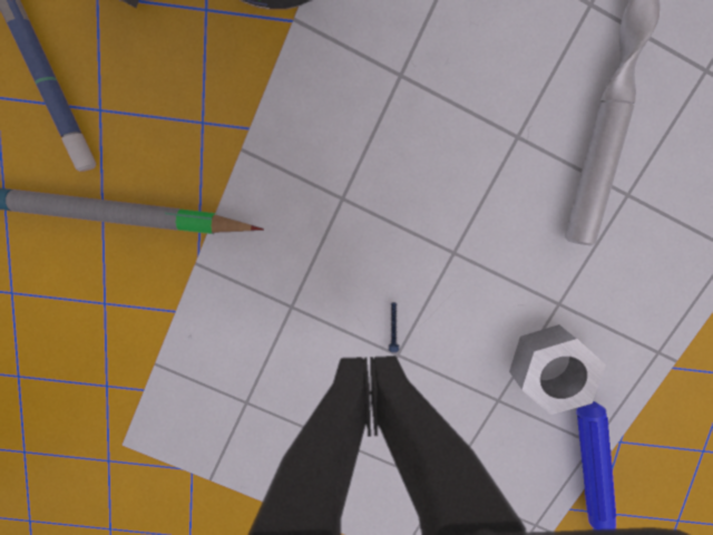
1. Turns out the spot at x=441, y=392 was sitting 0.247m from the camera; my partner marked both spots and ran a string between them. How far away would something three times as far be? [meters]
0.741
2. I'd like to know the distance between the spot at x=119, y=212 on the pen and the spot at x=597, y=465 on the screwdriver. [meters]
0.289
